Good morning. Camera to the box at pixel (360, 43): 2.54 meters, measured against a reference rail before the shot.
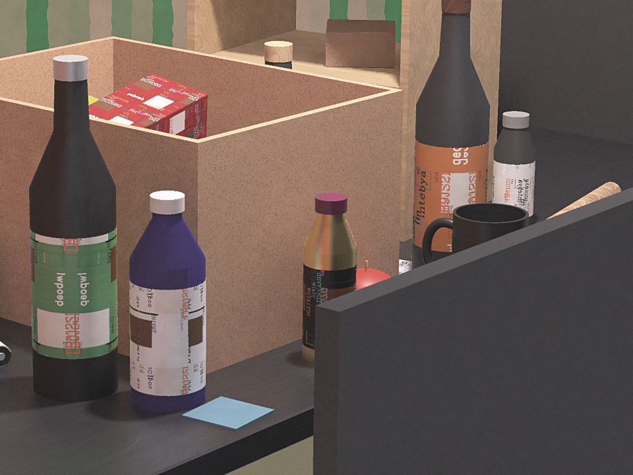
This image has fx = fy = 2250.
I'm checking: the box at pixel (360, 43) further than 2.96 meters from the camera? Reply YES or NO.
NO
